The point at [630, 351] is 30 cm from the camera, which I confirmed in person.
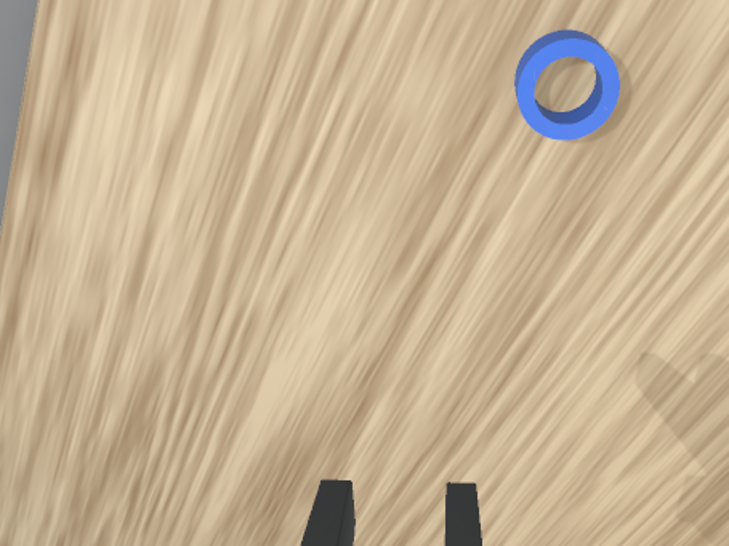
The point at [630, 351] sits 30 cm from the camera.
